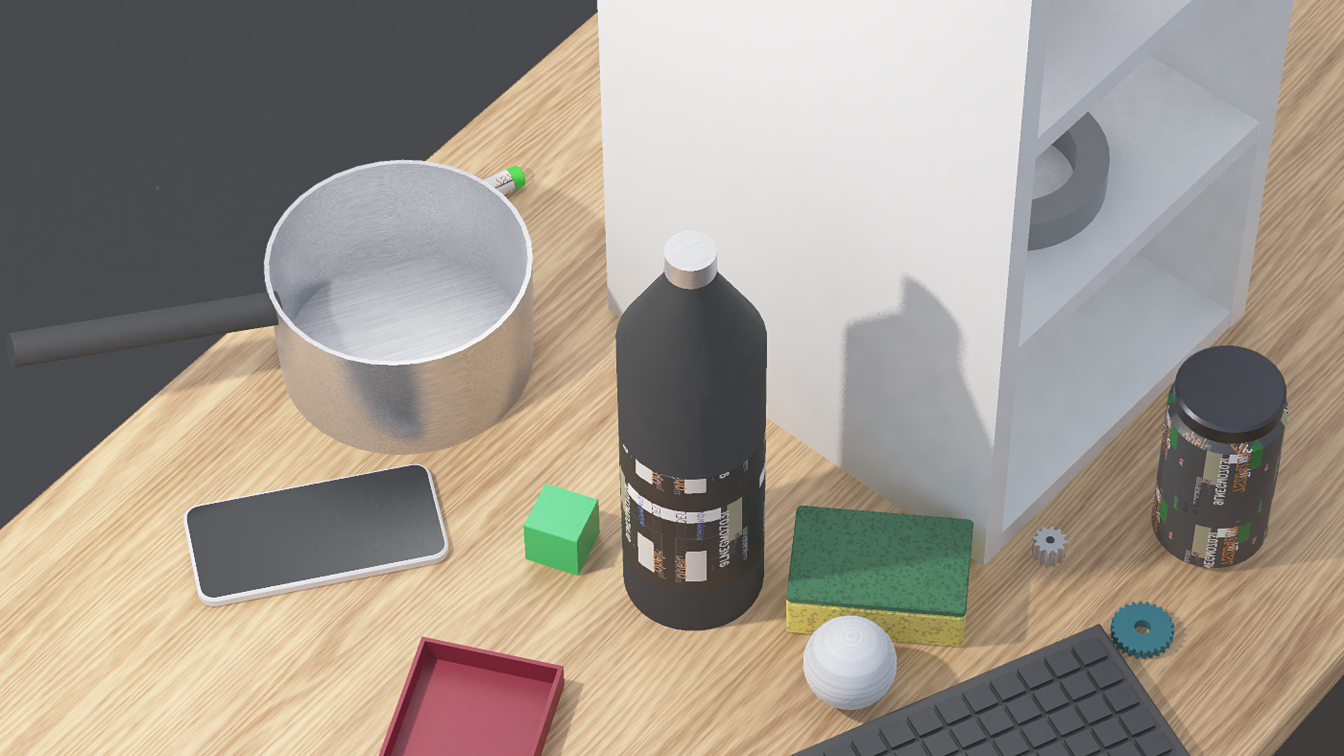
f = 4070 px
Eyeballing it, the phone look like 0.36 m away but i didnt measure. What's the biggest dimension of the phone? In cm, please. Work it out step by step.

Depth ~ 255.0 cm
Edges: (191, 558), (438, 510)
Size in pixels = sqrt((438 - 191)**2 + (558 - 510)**2) = 252 px
Real size = depth * size in pixels / focal length = 255.0 * 252 / 4070 = 15.8 cm
